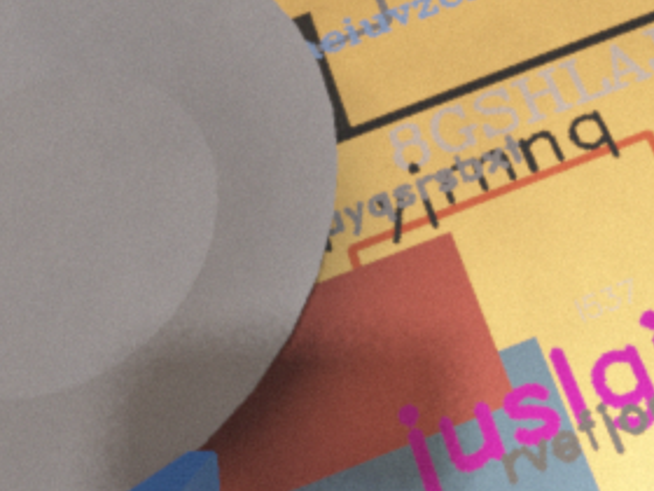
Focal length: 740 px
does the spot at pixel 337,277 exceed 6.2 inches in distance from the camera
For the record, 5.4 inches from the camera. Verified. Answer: no
